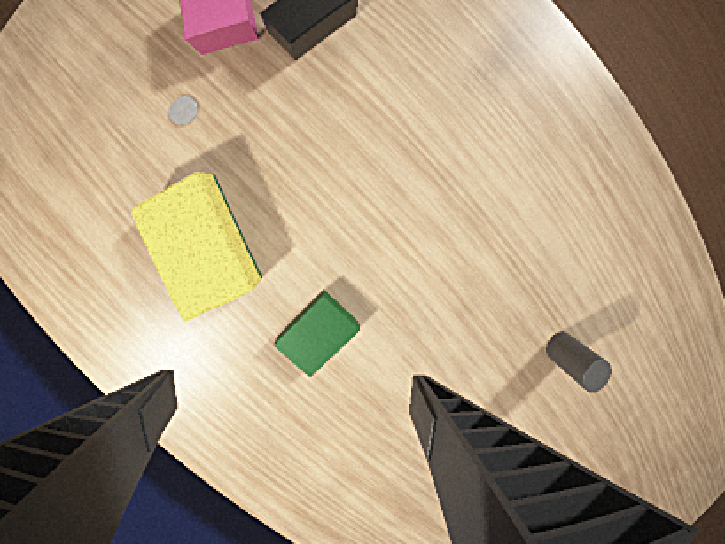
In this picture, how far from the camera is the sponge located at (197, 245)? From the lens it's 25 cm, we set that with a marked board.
25 cm
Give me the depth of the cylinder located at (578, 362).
27.5 cm
